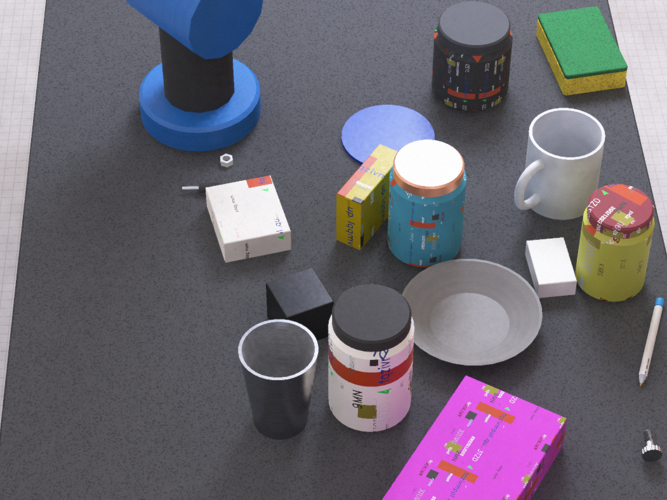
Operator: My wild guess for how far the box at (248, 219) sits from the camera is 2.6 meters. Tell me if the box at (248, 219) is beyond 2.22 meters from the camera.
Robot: No.
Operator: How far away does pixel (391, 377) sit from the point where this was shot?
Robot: 1.65 meters.
